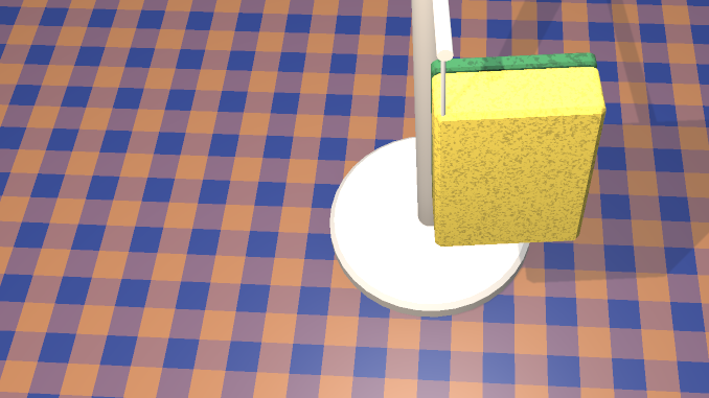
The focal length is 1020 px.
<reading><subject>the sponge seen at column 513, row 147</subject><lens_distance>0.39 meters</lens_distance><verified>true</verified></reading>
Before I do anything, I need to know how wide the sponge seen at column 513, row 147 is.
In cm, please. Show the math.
Depth = 39.0 cm (your figure)
Endpoints: (432, 153), (598, 145)
Span in the image = sqrt((598 - 432)^2 + (153 - 145)^2) = 166 px
True span = depth * span in the image / focal length = 39.0 * 166 / 1020 = 6.3 cm
